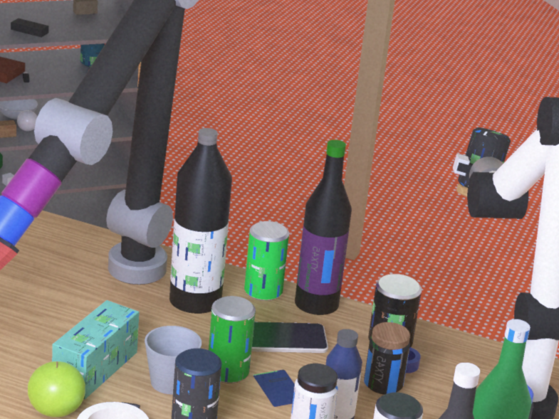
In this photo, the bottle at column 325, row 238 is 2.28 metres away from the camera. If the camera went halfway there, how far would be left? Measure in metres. That would be 1.14 metres.
